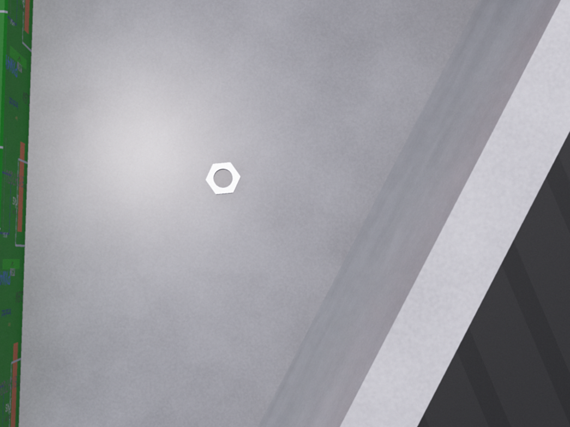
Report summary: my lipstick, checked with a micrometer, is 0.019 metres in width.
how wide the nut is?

approximately 0.011 metres

